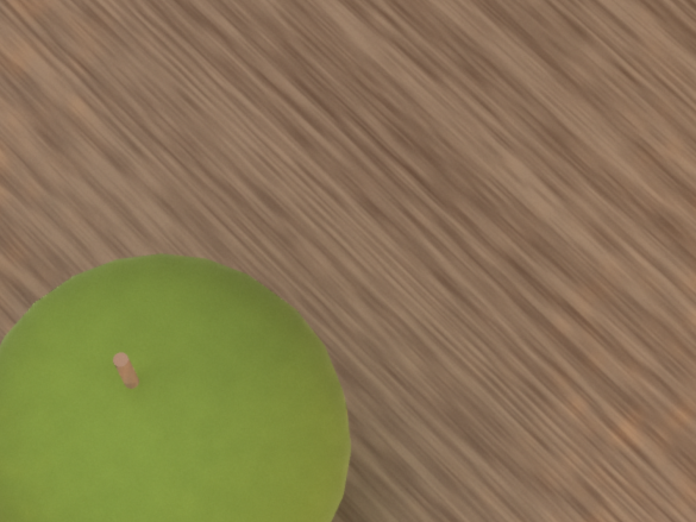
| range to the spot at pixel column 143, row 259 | 43.5 cm |
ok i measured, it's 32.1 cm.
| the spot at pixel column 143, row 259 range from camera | 32.1 cm |
